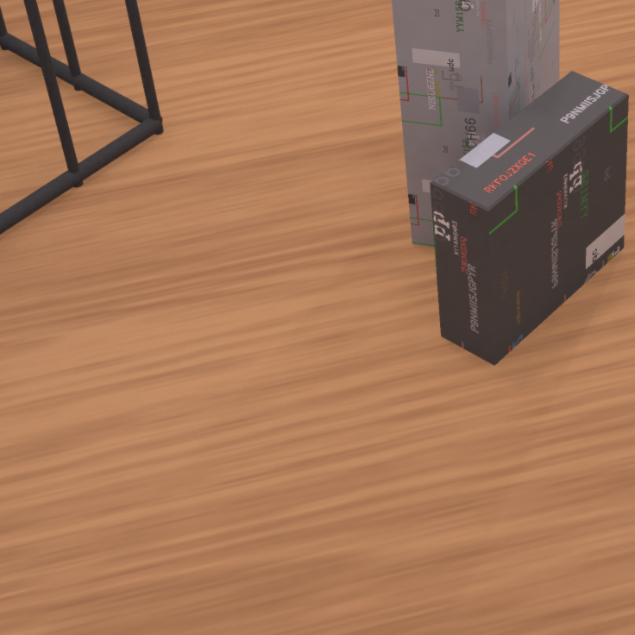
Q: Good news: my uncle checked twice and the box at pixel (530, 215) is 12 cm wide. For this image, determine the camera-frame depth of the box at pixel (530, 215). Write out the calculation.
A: Real size = 12.0 cm (your figure)
Edge pixels: (438, 296), (627, 124)
Apparent size = √((627 - 438)² + (296 - 124)²) = 256 px
Focal length ≈ 1640 px
Depth = focal length · real size / apparent size = 1640 · 12.0 / 256 = 76.9 cm
